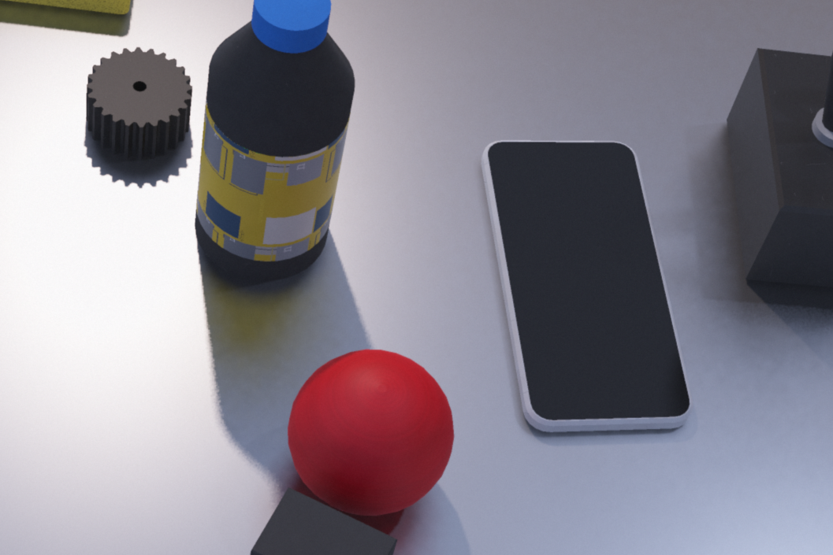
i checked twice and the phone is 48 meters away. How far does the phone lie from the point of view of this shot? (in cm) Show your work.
48 meters can't be right, so I'll go by the picture.
Physical size ~ 7.7 cm
Edge pixels: (504, 298), (663, 271)
Size in pixels = sqrt((663 - 504)**2 + (298 - 271)**2) = 161 px
Focal length ~ 1940 px
Distance from the camera = focal length * physical size / size in pixels = 1940 * 7.7 / 161 = 92.8 cm
